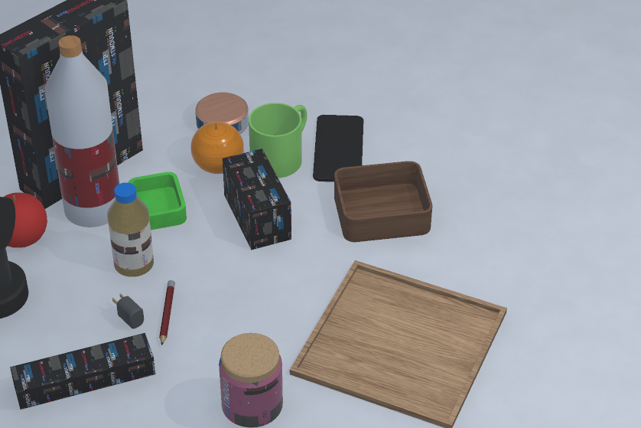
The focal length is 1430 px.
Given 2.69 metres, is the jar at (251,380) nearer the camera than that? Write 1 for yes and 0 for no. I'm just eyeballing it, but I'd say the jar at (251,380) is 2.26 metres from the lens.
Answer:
1
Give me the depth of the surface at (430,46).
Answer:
The surface at (430,46) has a depth from the camera of 2.48 metres.
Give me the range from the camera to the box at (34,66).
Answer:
The z-distance from the camera to the box at (34,66) is 2.01 metres.
